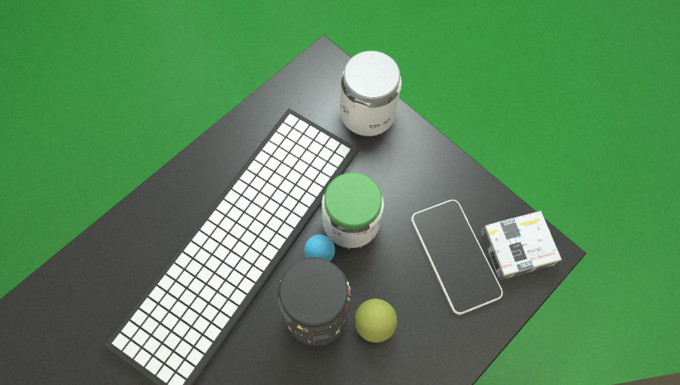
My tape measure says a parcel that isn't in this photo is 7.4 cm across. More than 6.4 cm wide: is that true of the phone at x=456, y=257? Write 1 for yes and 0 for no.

1

